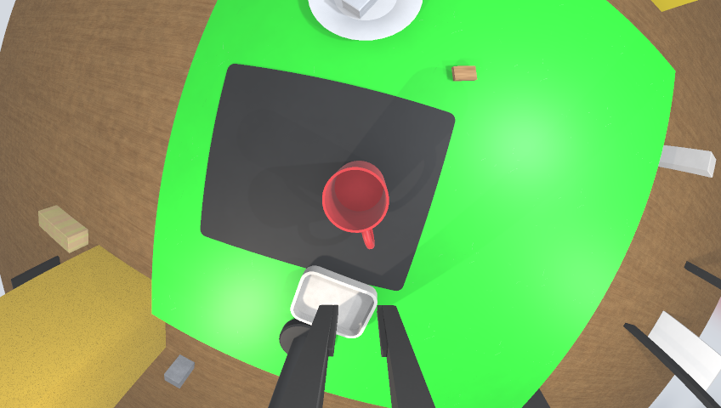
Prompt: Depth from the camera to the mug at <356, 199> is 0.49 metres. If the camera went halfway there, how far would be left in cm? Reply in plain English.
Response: That comes to 24.5 cm.

